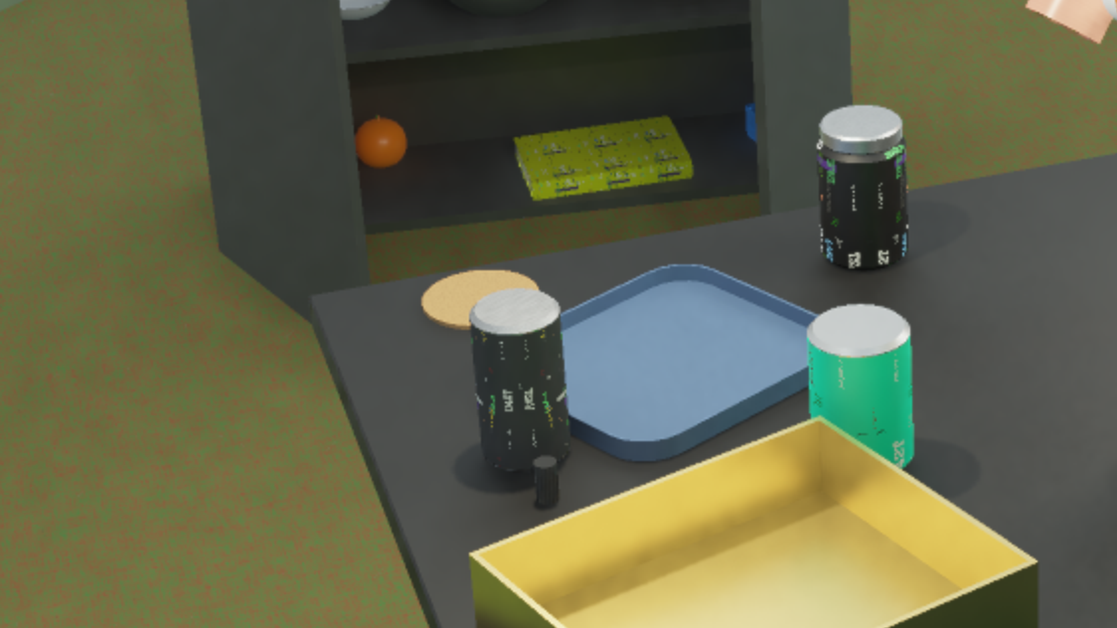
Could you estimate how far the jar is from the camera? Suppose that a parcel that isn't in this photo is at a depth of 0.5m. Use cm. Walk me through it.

Real span ≈ 13.2 cm
Endpoints: (859, 106), (865, 268)
Apparent span = √((865 − 859)² + (268 − 106)²) = 162 px
Focal length ≈ 3270 px
Depth = focal length × real span / apparent span = 3270 × 13.2 / 162 = 266.4 cm
